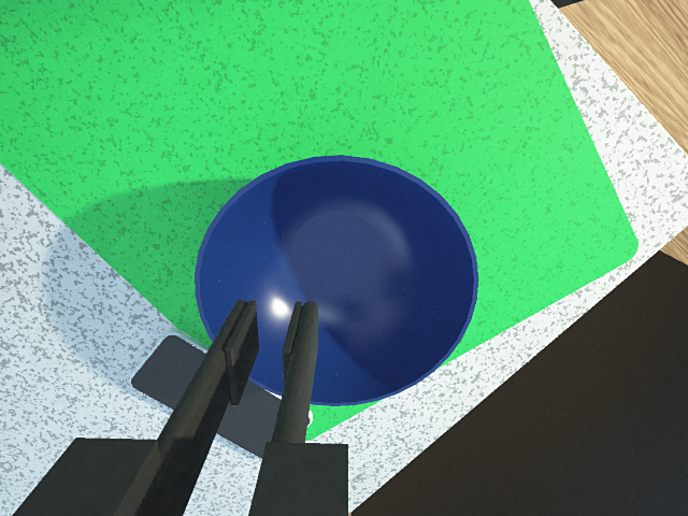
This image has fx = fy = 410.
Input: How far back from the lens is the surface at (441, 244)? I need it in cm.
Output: 27.9
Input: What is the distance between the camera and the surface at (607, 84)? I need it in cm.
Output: 27.7
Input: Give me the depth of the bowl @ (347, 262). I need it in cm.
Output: 32
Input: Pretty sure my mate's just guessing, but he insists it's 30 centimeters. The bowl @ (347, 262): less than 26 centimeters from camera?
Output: no
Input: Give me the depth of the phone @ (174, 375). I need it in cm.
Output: 35.6
